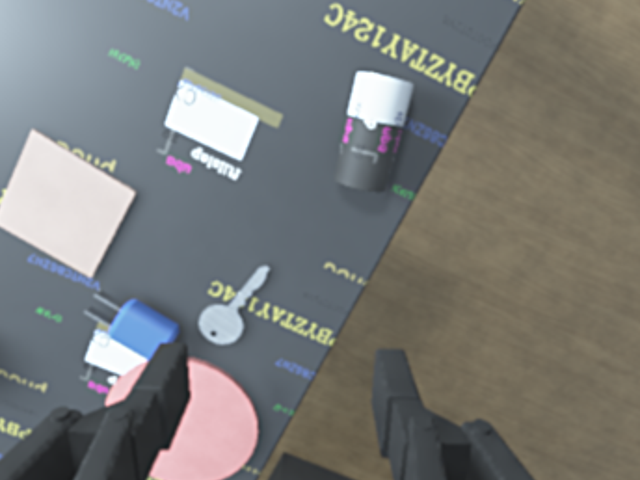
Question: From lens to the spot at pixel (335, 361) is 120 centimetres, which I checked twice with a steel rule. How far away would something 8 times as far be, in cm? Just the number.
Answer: 960

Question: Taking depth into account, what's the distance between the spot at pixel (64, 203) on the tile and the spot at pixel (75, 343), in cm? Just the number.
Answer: 8.6

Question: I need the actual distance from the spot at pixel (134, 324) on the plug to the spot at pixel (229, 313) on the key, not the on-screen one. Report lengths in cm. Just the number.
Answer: 5.1

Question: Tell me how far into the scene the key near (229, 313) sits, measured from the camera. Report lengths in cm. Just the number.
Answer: 25.3

